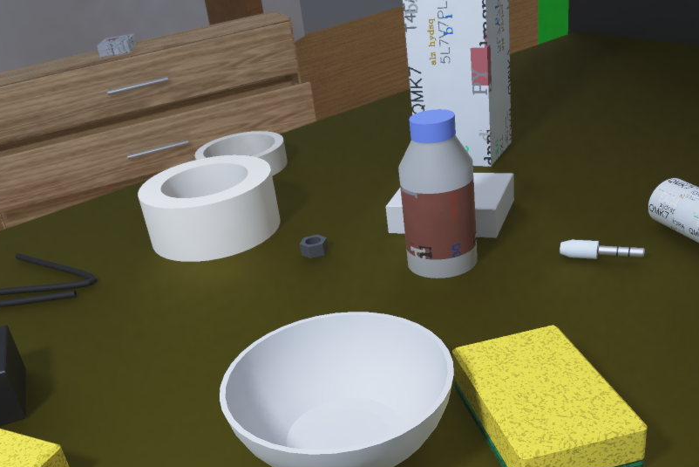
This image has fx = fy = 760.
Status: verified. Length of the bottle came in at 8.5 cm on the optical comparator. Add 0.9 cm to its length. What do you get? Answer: 9.4 cm
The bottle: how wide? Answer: Approximately 3.6 cm
